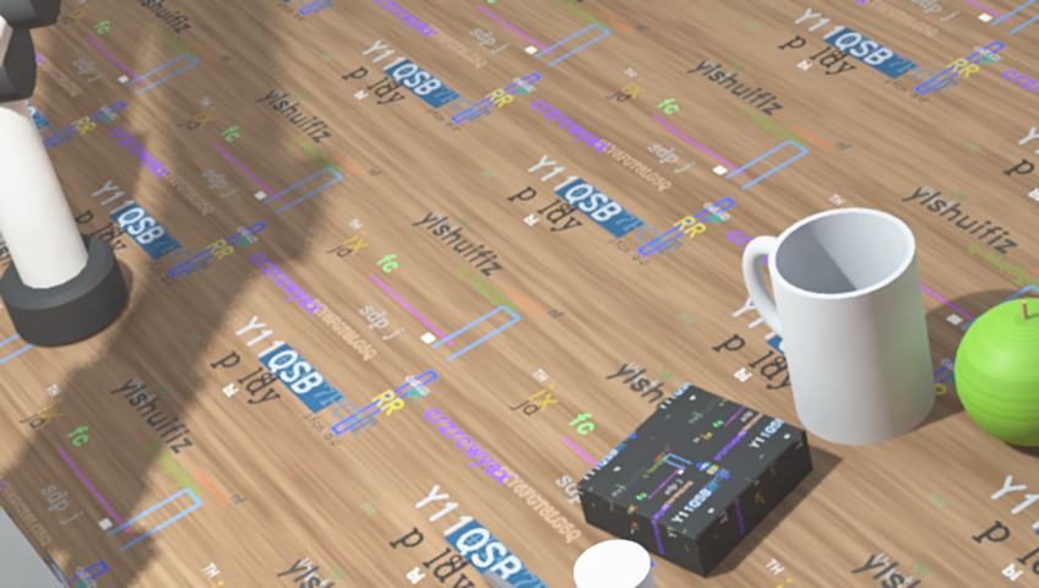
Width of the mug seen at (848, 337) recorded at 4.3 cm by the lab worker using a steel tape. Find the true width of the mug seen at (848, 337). 4.3 cm
